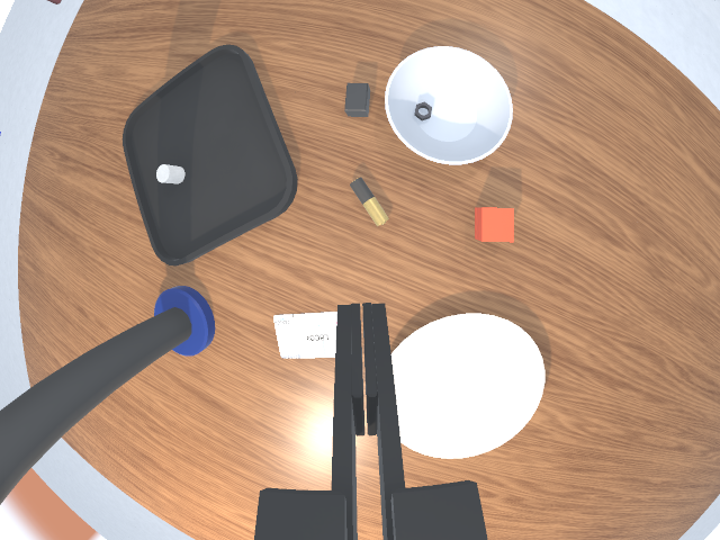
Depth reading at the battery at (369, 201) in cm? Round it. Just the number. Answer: 31
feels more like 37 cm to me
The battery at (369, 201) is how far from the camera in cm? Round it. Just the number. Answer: 31
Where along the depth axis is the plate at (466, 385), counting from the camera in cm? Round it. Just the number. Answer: 34
